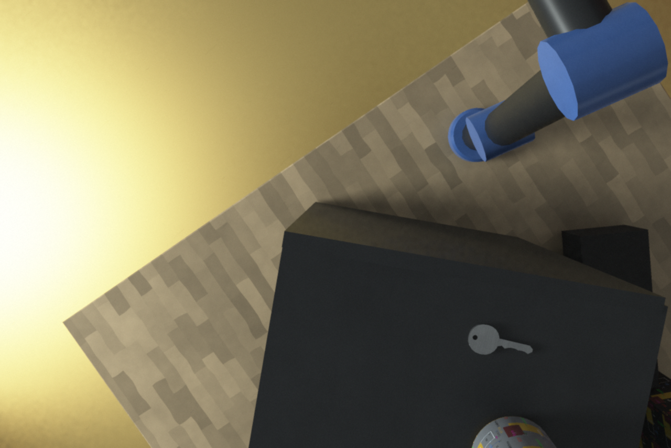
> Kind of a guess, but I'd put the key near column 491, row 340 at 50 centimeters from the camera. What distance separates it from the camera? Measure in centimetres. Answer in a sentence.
Along the camera's viewing axis, the key near column 491, row 340 is 60.6 cm out.
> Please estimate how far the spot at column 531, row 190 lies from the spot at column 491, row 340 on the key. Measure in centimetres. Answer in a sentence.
The vector from the spot at column 491, row 340 on the key to the spot at column 531, row 190 has a length of 57.1 cm.
